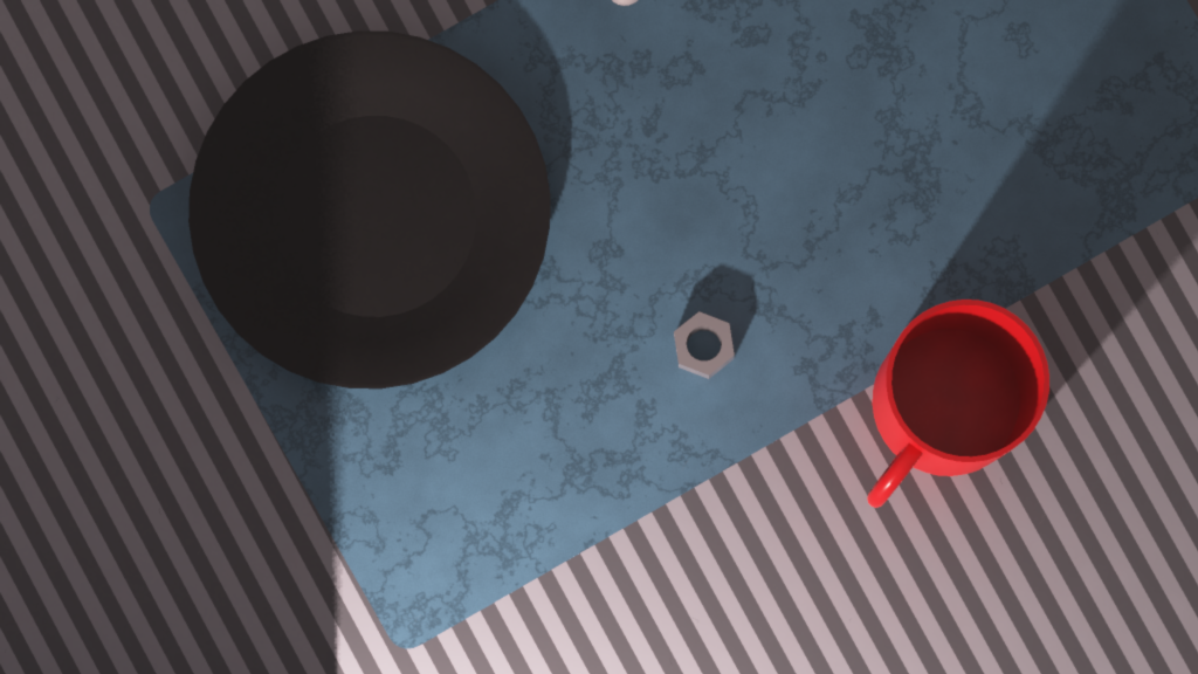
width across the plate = 0.21 metres
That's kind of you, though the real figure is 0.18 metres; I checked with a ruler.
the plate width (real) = 0.18 metres
